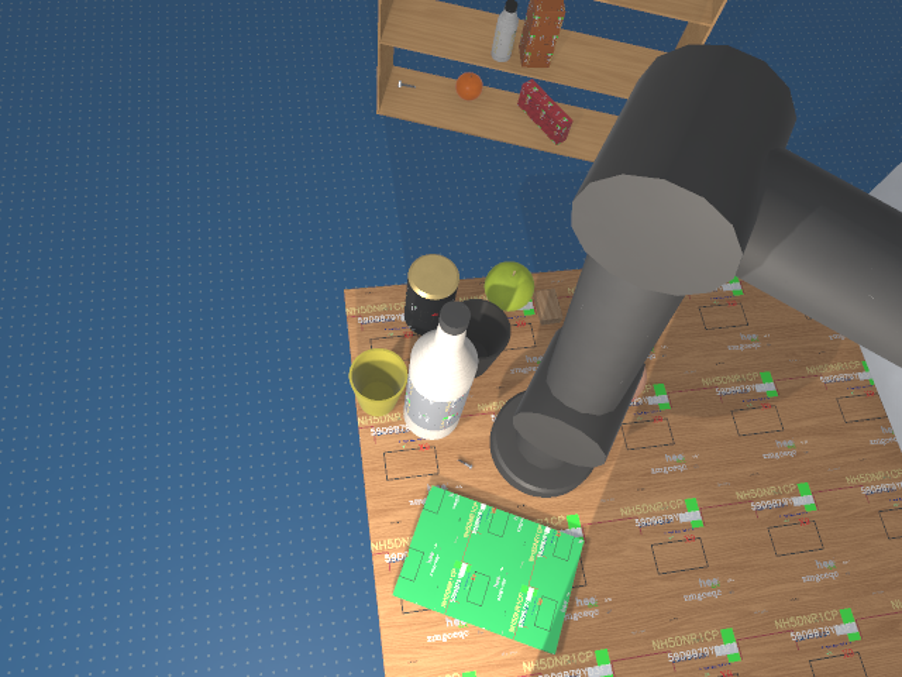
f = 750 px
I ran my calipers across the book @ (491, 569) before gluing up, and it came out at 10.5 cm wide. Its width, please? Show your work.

True size = 10.5 cm (as stated)
There's nothing to calculate: the width is 10.5 cm.
